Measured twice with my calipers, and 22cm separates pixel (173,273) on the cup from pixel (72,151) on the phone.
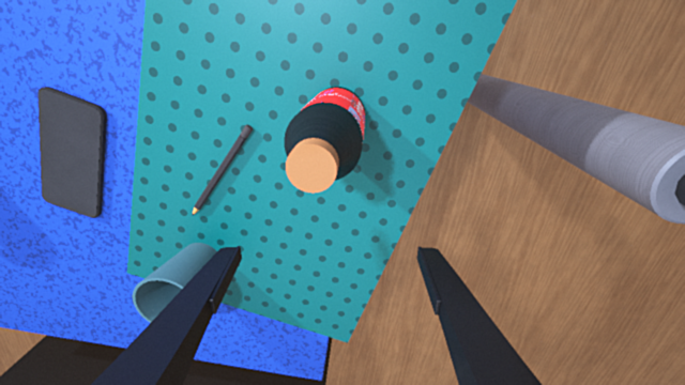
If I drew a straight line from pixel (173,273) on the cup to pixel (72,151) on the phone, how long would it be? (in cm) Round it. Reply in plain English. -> It comes to 22cm.
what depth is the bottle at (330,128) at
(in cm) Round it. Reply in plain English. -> 25cm from the camera.
